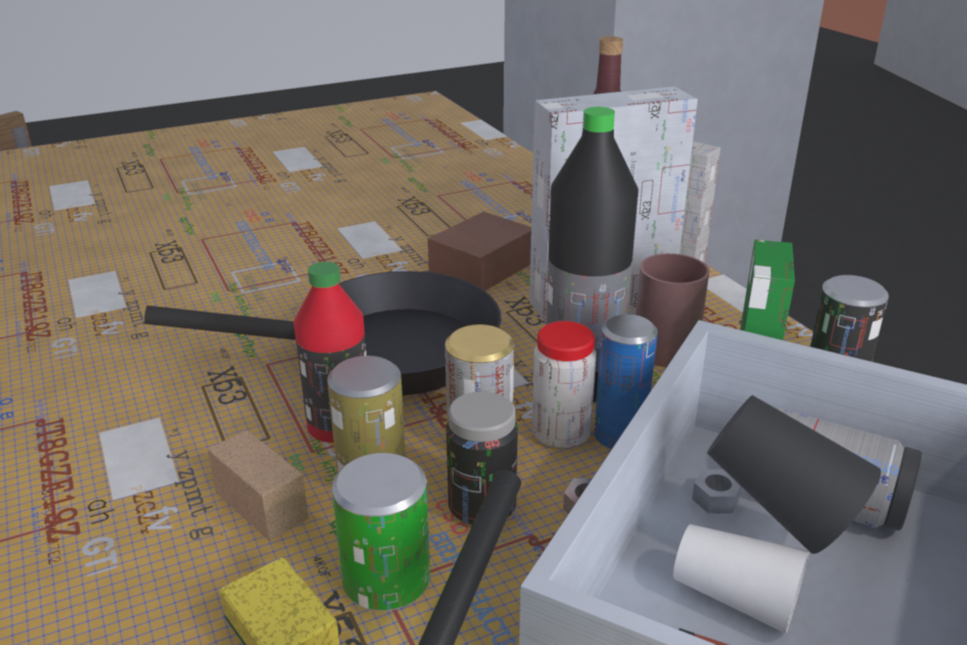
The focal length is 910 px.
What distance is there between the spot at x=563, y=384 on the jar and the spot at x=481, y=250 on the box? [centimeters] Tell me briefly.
Approximately 36.8 cm.
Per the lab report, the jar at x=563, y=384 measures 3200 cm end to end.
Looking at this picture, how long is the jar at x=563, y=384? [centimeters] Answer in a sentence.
That 3200 cm doesn't fit this picture. I'd estimate 12.8 cm.
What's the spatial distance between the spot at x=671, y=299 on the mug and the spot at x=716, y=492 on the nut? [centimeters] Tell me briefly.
Around 25.4 cm, point to point.
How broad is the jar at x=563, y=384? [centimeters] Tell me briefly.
5.8 cm
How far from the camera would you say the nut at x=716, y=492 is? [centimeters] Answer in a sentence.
I'd say 83.1 cm.
